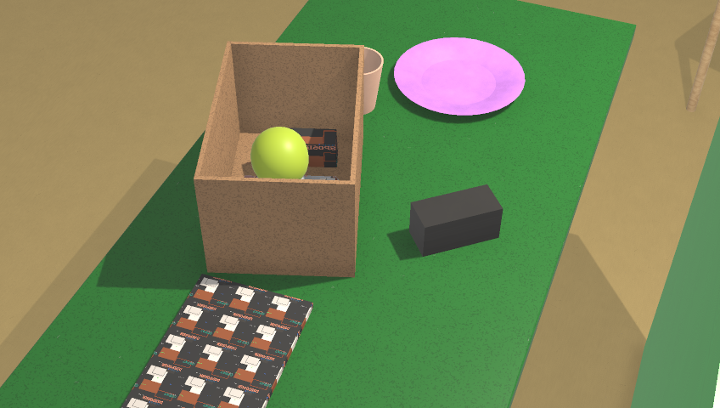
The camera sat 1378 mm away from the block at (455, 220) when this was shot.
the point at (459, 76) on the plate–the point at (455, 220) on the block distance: 420 mm
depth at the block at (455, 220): 1378 mm
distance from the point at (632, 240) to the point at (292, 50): 1502 mm
